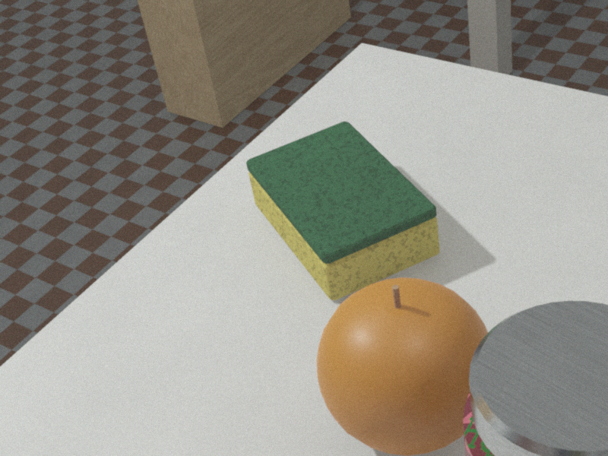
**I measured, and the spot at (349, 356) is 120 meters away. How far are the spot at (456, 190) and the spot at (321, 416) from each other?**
Close to 0.16 meters.

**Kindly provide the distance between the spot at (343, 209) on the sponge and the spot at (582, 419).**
About 0.26 meters, straight-line.

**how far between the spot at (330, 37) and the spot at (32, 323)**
Just about 1.05 meters.

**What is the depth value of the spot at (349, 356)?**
That 120 meters doesn't fit this picture. I'd estimate 0.4 meters.

